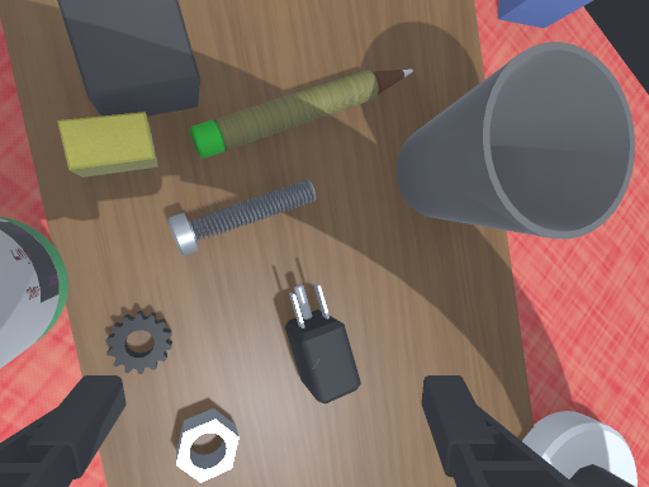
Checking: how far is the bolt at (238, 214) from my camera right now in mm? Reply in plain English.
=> 199mm or so.
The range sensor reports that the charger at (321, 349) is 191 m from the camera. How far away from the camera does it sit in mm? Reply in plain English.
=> It looks closer to 191mm, so I'd double-check that 191 m.
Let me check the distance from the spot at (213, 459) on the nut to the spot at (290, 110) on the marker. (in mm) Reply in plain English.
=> 172mm
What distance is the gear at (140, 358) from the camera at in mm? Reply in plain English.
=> Around 193mm.
